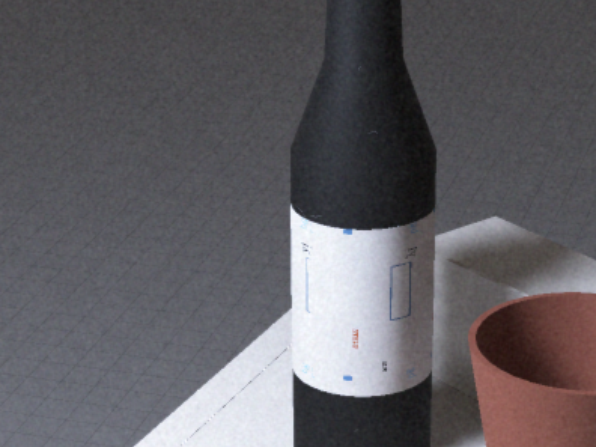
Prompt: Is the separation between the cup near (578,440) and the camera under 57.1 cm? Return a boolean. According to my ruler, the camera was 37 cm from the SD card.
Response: false

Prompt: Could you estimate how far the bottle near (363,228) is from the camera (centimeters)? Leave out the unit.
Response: 78

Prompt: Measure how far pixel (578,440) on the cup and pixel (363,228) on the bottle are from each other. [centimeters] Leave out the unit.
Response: 12.1

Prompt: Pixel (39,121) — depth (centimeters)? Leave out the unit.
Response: 212.1

